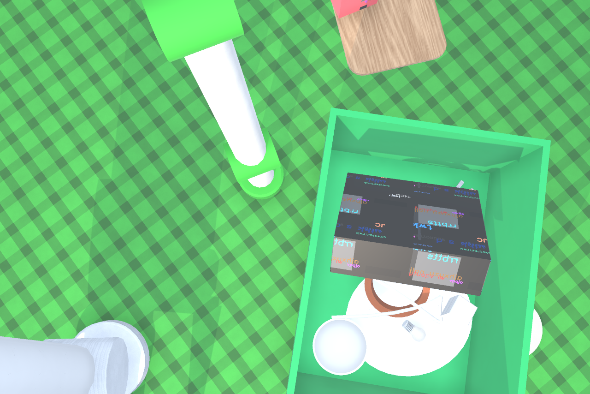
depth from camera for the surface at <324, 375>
92.4 cm

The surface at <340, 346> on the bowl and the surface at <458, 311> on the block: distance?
20.4 cm

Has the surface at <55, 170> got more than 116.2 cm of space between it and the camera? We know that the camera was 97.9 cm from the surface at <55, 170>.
no

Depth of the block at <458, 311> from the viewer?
76.6 cm

